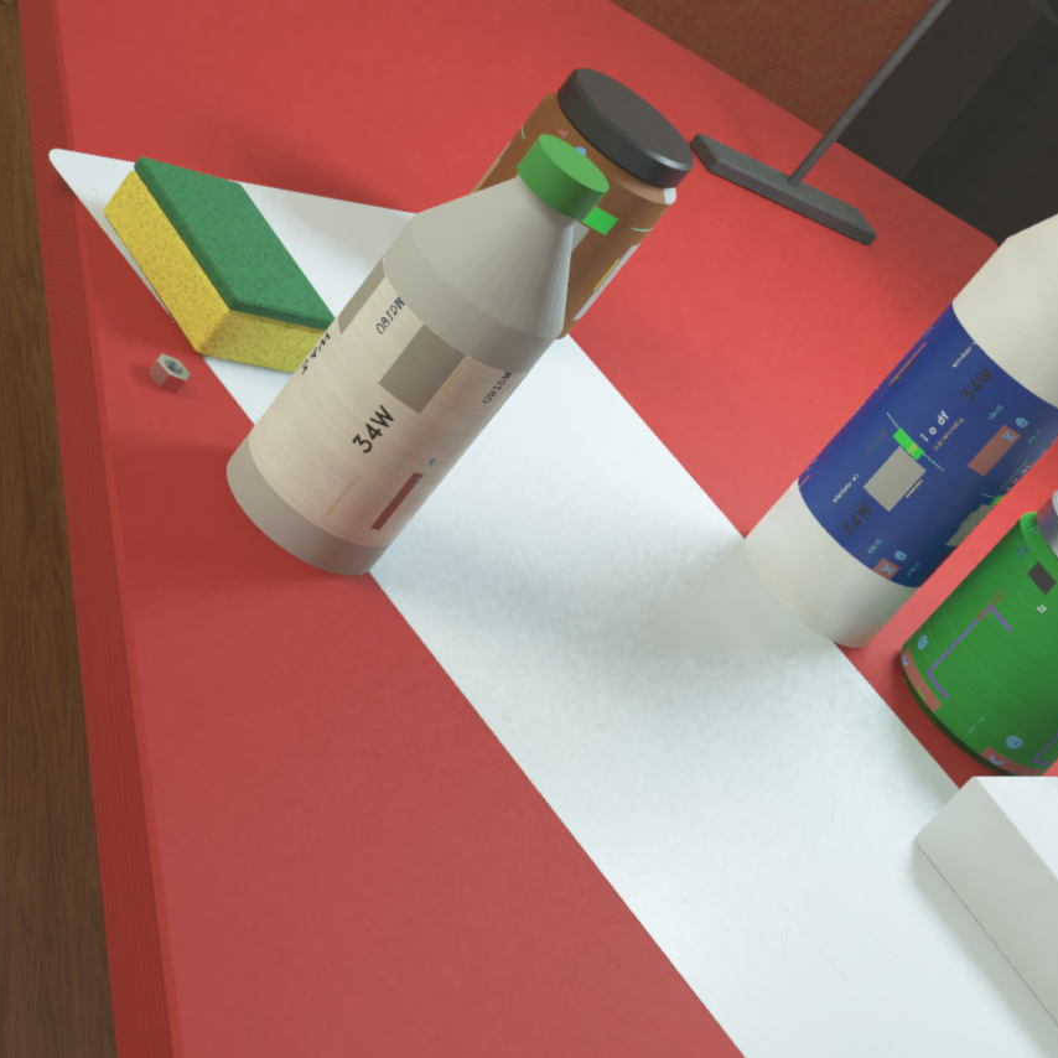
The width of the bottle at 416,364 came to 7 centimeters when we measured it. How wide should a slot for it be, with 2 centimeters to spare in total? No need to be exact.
9 centimeters
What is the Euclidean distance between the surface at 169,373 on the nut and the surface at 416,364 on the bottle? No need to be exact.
about 13 centimeters
